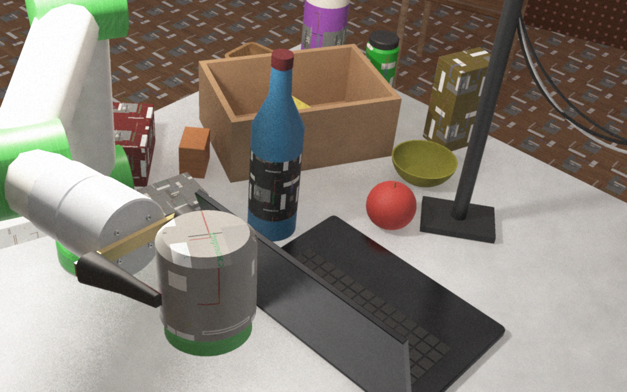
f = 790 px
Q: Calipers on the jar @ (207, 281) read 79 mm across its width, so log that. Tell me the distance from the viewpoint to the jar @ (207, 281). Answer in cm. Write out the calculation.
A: Actual size = 7.9 cm, as given
Endpoints: (157, 283), (256, 283)
Size in pixels = 256 - 157 = 99 px
Depth = focal length * actual size / size in pixels = 790 * 7.9 / 99 = 63.0 cm
